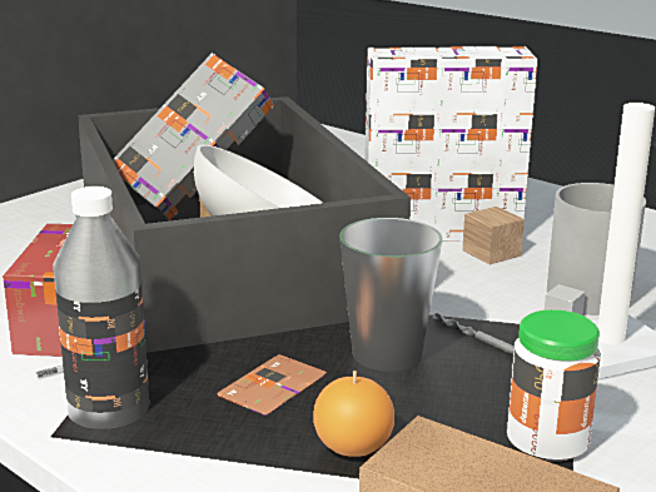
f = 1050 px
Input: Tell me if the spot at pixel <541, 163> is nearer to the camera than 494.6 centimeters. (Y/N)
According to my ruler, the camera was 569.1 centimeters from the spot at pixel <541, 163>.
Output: N
